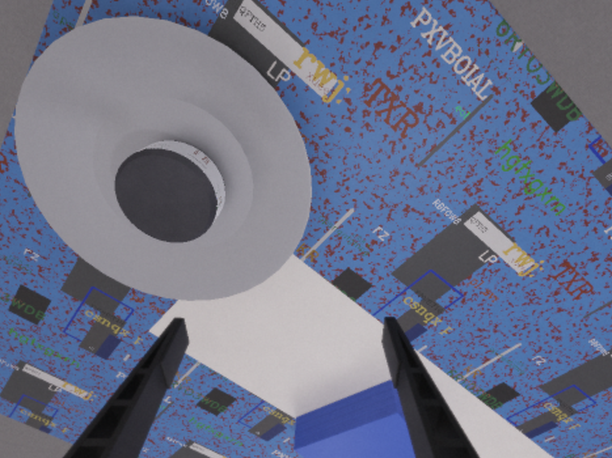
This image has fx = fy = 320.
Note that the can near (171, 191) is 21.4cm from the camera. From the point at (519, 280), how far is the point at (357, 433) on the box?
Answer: 21.3cm.
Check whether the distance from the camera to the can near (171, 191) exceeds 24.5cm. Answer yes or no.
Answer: No.
